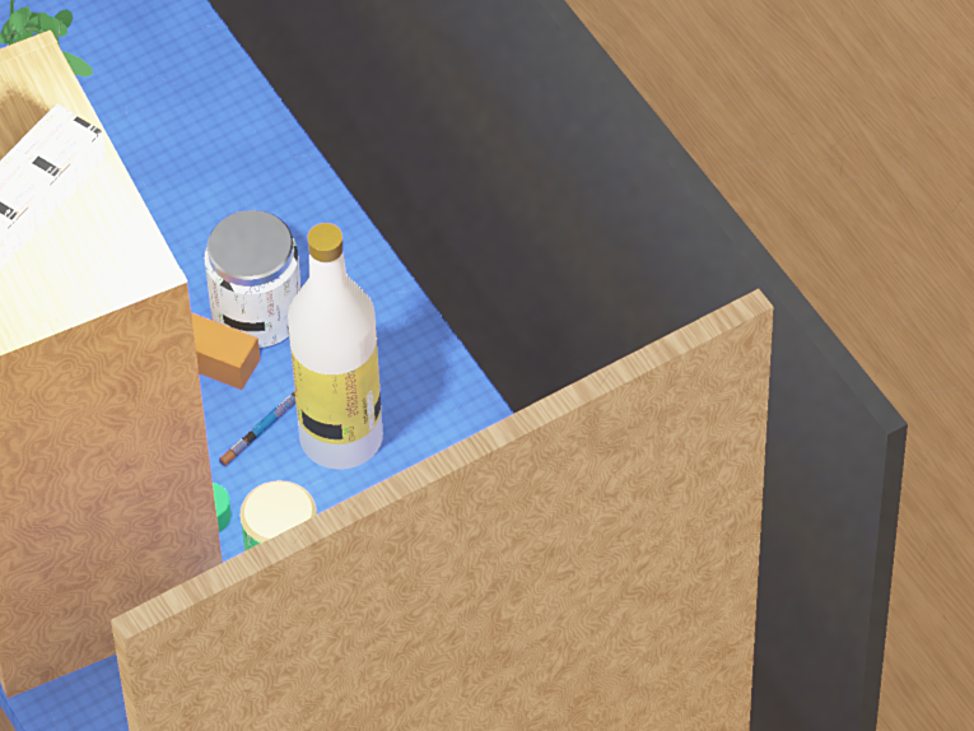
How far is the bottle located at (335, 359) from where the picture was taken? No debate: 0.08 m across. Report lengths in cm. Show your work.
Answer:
Physical size = 8.0 cm, as given
Edge pixels: (290, 348), (376, 342)
Size in pixels = √((376 − 290)² + (348 − 342)²) = 86 px
Focal length ≈ 4360 px
Distance = focal length × physical size / size in pixels = 4360 × 8.0 / 86 = 405.6 cm
